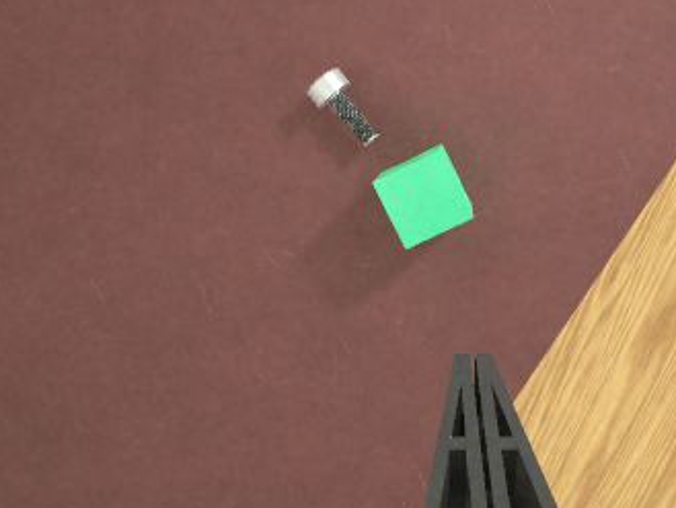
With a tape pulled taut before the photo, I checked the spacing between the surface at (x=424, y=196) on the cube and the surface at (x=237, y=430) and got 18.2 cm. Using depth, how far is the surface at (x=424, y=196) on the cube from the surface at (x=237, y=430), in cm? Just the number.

18.2

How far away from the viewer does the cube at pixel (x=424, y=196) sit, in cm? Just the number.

25.6

